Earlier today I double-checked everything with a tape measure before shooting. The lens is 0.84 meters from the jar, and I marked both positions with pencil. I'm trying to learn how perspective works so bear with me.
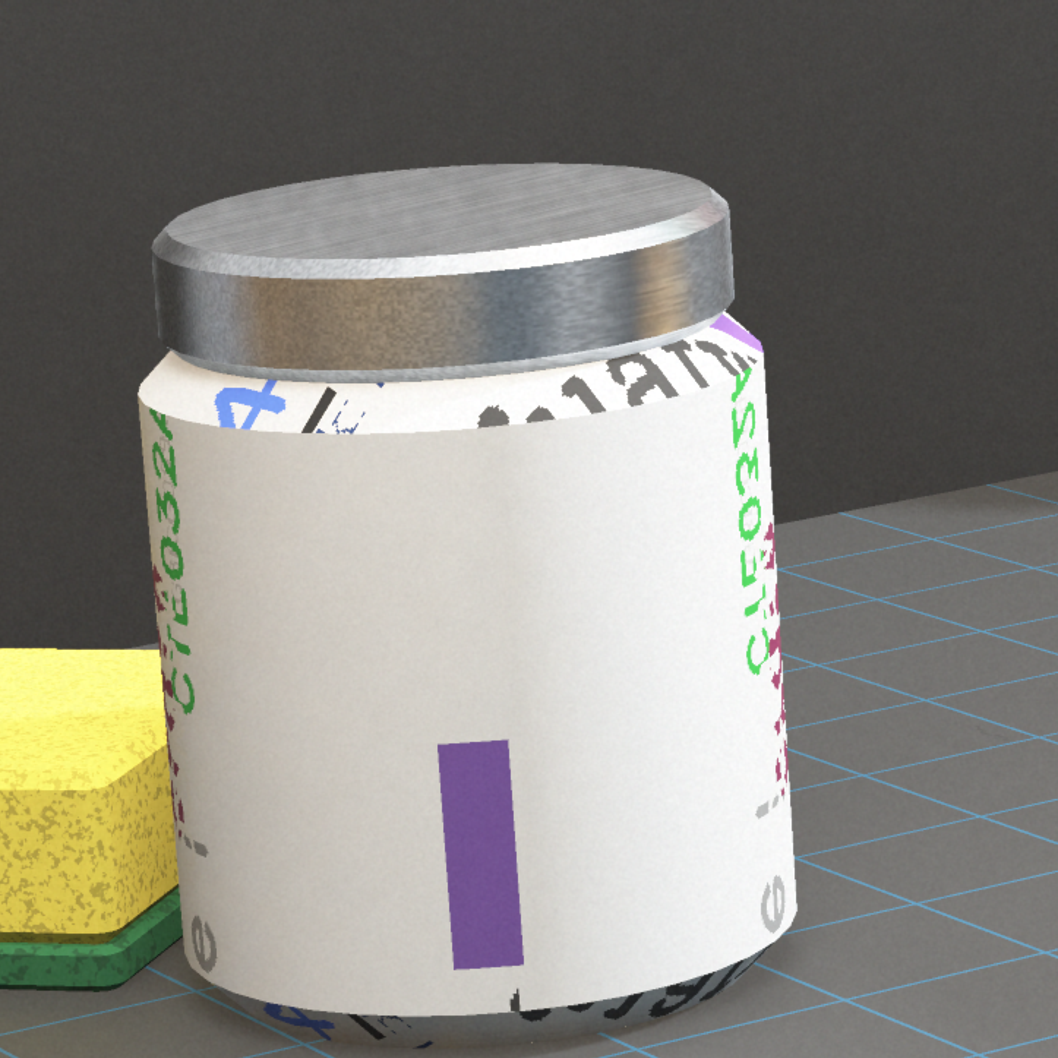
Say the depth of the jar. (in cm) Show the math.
Distance ≈ 84.0 cm (your figure)
No estimate is needed, so the answer is 84.0 cm.
